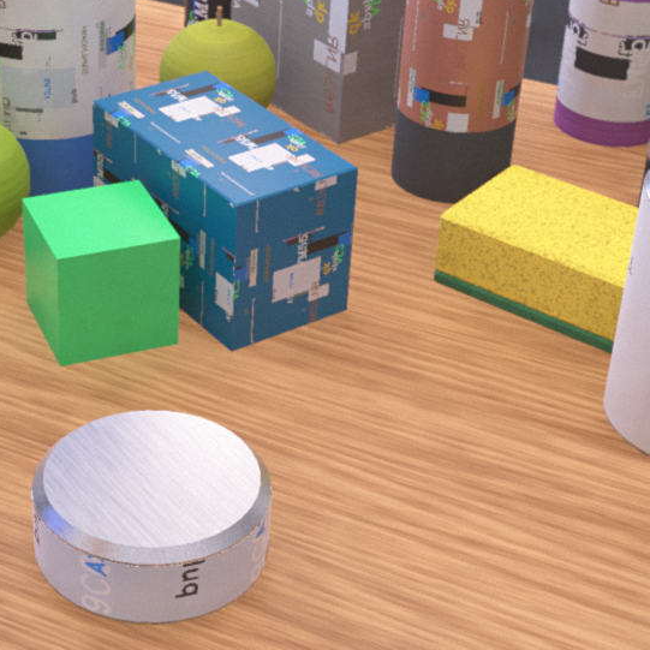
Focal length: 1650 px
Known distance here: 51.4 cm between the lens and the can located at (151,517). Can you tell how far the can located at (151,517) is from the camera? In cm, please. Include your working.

Depth = 51.4 cm (as stated)
So the depth is 51.4 cm.
